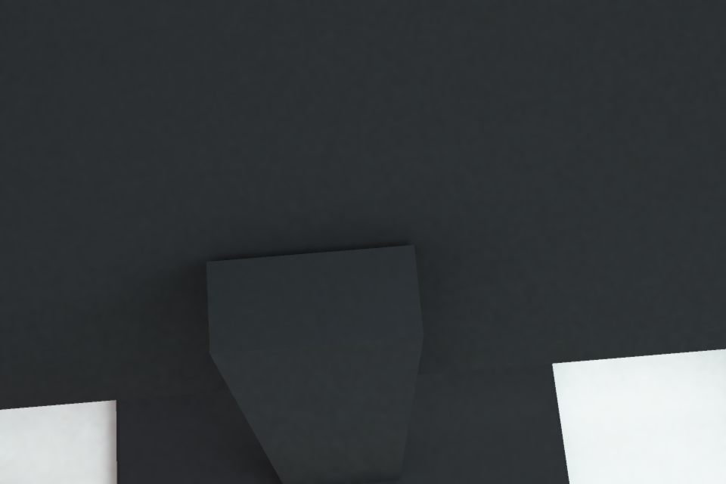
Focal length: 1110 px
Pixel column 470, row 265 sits 318 mm from the camera.
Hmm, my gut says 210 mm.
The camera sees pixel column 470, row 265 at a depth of 318 mm.
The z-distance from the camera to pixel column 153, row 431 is 547 mm.
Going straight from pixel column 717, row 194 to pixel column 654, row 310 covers 107 mm.
